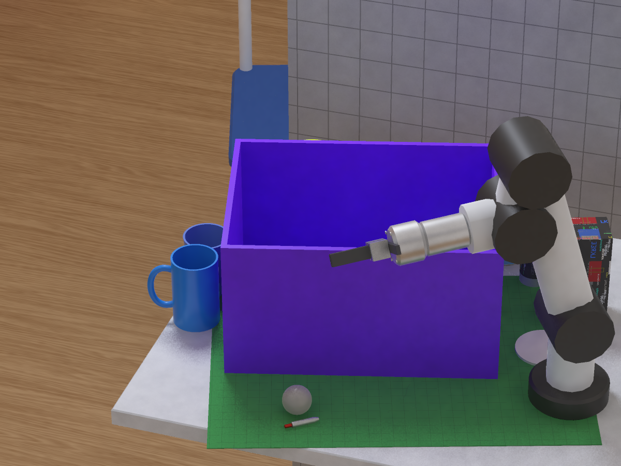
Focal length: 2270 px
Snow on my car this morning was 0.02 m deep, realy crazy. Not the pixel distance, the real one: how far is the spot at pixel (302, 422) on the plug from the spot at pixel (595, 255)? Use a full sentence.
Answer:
The Euclidean distance from the spot at pixel (302, 422) on the plug to the spot at pixel (595, 255) measures 0.51 m.
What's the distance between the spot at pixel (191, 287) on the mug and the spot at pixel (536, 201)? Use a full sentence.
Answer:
As the crow flies, the spot at pixel (191, 287) on the mug to the spot at pixel (536, 201) is 0.61 m.
